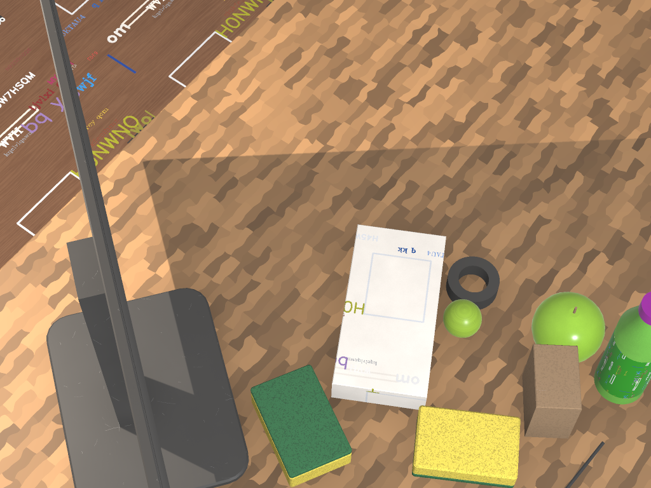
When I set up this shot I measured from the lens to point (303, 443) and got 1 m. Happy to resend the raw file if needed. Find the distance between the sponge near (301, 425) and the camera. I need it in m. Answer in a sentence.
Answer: The camera is separated from the sponge near (301, 425) by 1 m.
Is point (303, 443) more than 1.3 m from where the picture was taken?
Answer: no
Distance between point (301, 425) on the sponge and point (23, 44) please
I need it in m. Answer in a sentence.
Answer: The distance from point (301, 425) on the sponge to point (23, 44) is 1.1 m.
